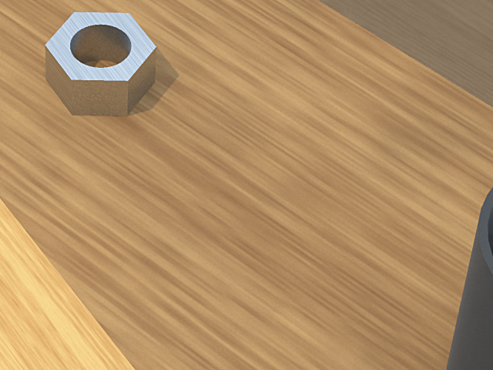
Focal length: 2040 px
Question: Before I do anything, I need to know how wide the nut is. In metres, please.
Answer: 0.044

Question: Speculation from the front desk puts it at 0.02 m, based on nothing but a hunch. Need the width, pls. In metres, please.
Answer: 0.044

